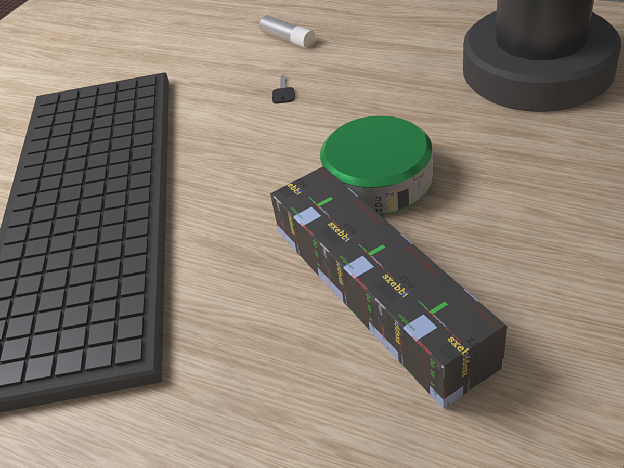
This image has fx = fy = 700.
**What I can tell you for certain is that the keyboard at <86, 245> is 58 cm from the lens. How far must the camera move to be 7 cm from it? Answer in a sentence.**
It works out to 51 cm.

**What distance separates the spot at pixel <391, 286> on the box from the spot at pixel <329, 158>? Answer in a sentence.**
I get 15.9 cm.

